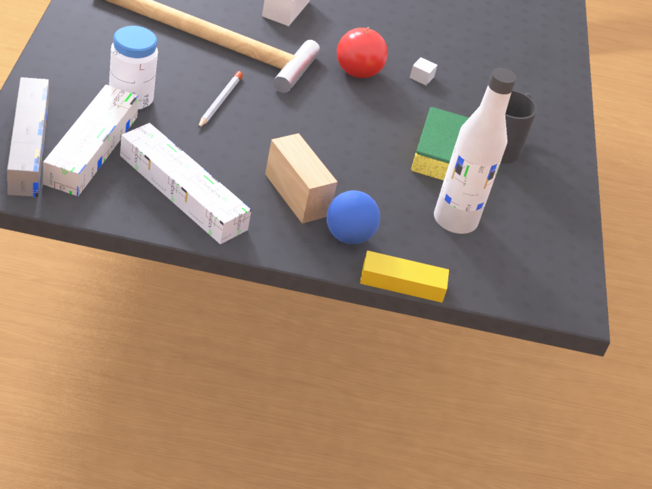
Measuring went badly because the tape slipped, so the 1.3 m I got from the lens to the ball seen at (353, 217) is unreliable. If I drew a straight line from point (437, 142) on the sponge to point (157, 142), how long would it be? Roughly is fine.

about 0.4 m

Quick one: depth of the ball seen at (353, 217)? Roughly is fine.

about 1.4 m

